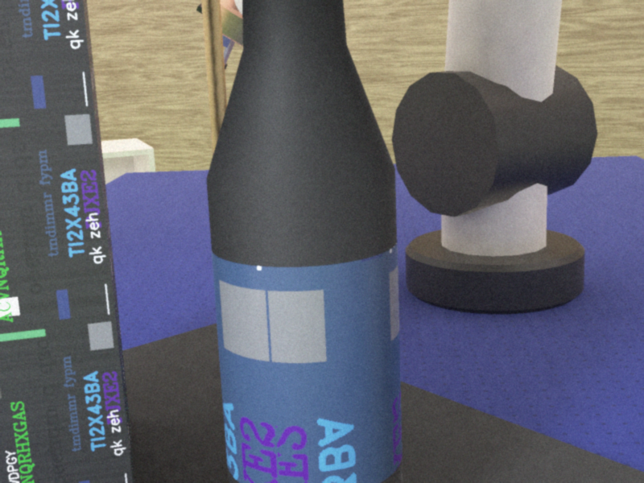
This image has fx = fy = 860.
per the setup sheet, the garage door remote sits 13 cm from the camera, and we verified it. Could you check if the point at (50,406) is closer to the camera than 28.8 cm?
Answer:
yes
